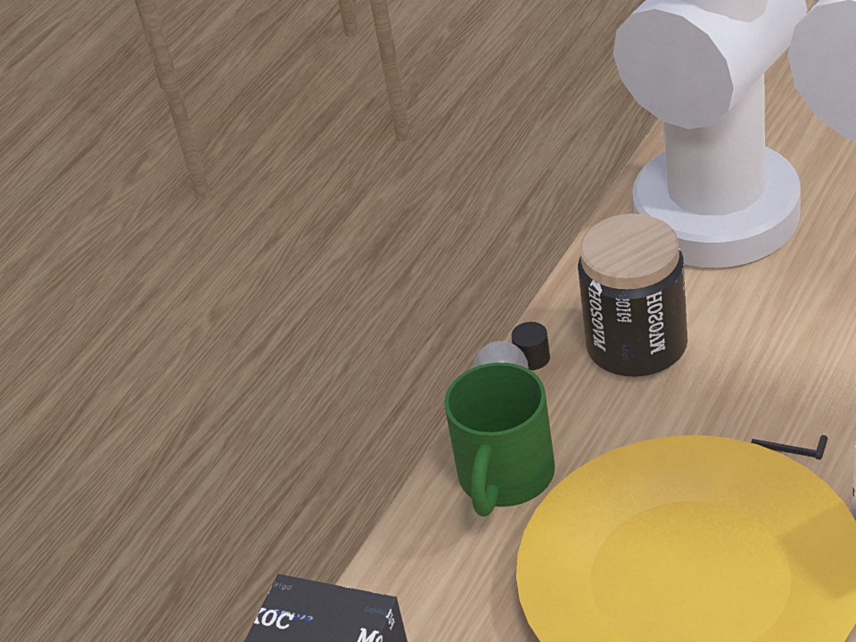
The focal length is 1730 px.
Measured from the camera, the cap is 1.34 metres away.
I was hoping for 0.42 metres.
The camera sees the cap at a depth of 1.34 metres.
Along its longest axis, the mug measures 0.1 metres.
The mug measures 0.07 metres across.
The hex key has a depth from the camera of 1.25 metres.
